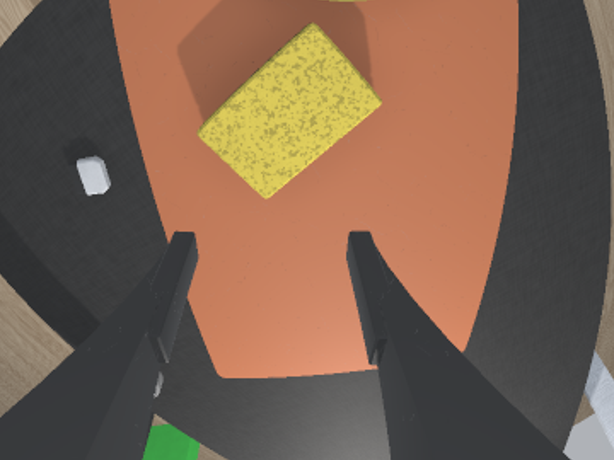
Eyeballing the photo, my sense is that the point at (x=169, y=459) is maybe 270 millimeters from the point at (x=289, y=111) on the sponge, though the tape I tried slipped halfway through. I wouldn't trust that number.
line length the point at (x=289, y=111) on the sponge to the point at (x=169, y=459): 2449 millimeters
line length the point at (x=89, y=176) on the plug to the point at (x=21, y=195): 102 millimeters
